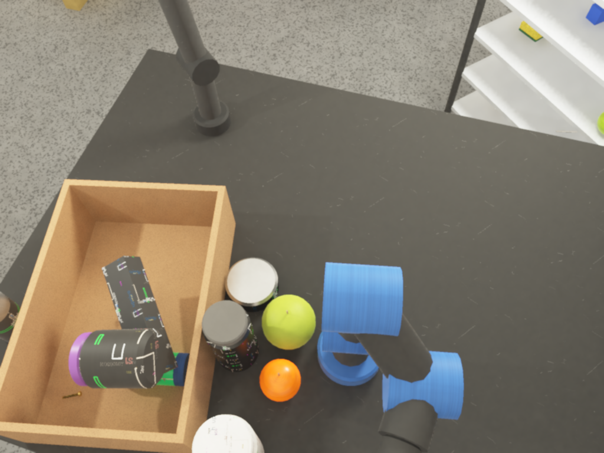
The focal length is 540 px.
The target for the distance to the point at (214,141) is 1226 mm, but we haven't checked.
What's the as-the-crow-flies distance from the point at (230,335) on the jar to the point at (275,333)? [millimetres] 99
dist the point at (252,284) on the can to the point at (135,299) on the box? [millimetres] 184
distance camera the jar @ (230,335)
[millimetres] 707
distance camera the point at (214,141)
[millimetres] 1045
